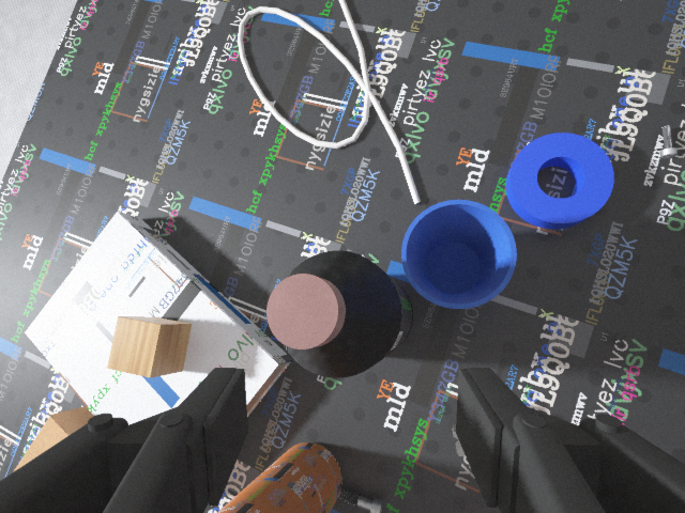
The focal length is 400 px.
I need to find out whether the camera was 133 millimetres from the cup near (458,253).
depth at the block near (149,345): 296 millimetres
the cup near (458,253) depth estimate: 319 millimetres
